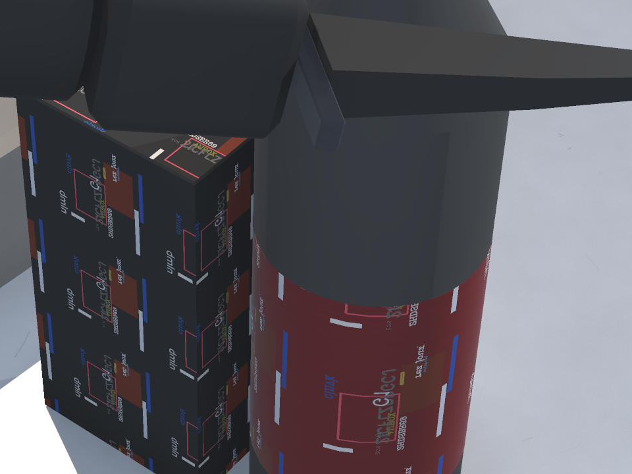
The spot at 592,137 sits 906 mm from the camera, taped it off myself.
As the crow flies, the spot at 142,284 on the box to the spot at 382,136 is 143 mm.
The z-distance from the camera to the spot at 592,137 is 906 mm.
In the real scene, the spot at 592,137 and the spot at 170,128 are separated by 504 mm, point to point.
